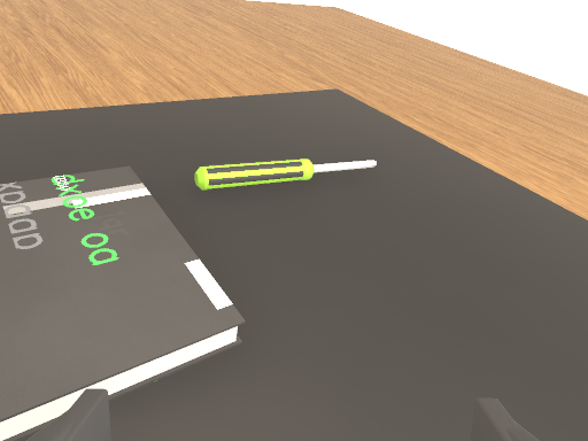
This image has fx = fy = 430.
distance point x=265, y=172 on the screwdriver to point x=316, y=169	3.8 cm
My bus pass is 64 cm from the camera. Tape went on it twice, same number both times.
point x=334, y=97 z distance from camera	43.5 cm
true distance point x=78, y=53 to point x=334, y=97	244.7 cm
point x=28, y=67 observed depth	208.8 cm
